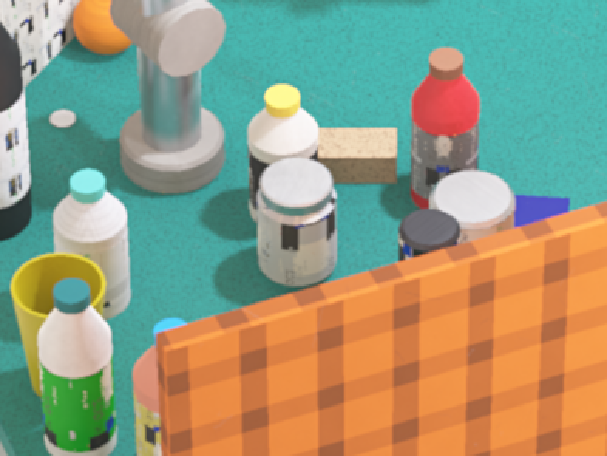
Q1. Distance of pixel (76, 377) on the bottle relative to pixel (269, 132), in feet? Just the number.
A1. 1.1

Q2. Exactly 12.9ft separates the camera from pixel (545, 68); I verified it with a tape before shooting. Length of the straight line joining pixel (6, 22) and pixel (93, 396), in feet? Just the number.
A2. 1.5

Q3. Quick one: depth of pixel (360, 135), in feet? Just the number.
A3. 12.5

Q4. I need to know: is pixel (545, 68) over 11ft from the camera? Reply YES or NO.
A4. YES

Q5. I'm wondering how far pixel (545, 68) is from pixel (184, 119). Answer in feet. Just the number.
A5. 1.2

